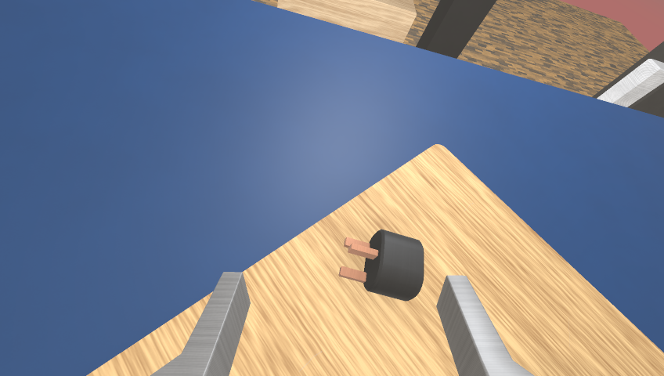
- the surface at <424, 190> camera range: 26.1 centimeters
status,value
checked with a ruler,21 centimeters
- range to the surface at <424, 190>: 21 centimeters
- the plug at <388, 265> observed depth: 14.2 centimeters
